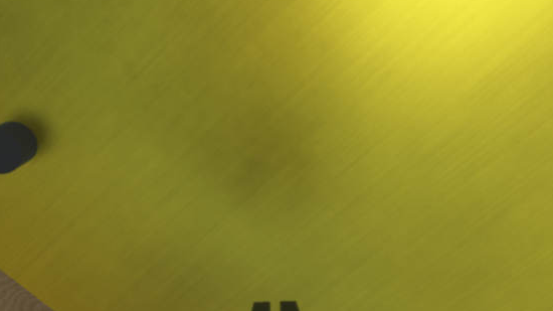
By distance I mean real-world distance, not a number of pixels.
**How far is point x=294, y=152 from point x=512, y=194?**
0.083 metres.

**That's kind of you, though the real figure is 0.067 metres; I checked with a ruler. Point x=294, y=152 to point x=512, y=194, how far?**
0.067 metres.

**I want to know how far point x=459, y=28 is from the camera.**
0.117 metres.

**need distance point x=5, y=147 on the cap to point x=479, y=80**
0.128 metres.

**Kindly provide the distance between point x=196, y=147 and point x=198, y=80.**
0.019 metres.

